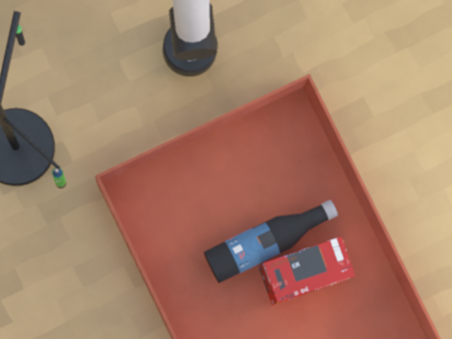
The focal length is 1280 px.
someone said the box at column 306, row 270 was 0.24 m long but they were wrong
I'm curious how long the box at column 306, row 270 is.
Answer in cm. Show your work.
Distance from the camera ~ 212.8 cm
Edge pixels: (264, 285), (348, 256)
Span in pixels = sqrt((348 - 264)**2 + (285 - 256)**2) = 89 px
Real span = distance from the camera * span in pixels / focal length = 212.8 * 89 / 1280 = 14.8 cm
